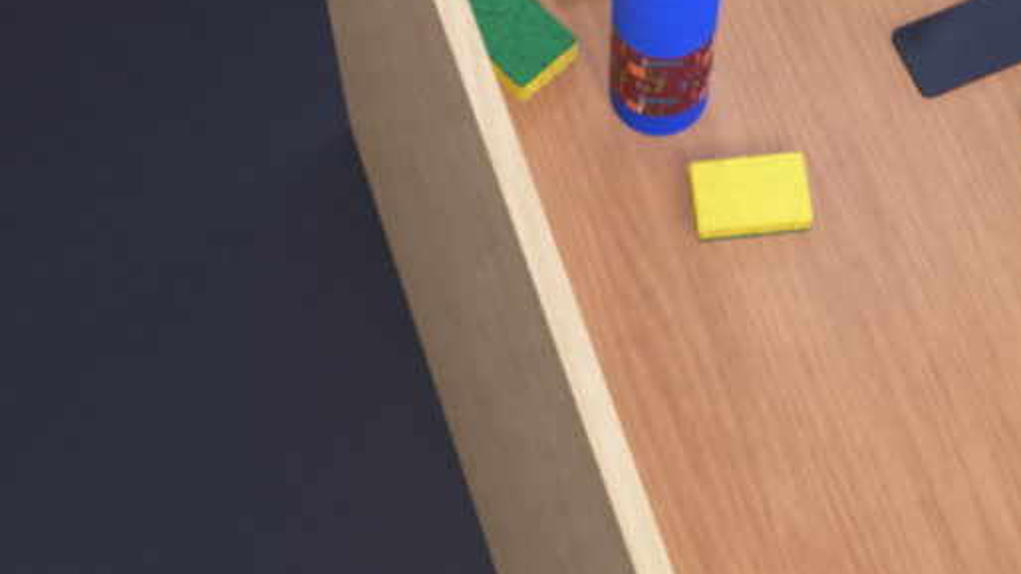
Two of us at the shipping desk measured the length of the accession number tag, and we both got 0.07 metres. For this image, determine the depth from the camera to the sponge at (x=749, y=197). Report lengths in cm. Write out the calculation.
Physical size ≈ 10.0 cm
Edge pixels: (691, 202), (808, 191)
Size in the image = √((808 - 691)² + (202 - 191)²) = 118 px
Focal length ≈ 2430 px
Distance from the camera = focal length · physical size / size in the image = 2430 · 10.0 / 118 = 205.9 cm
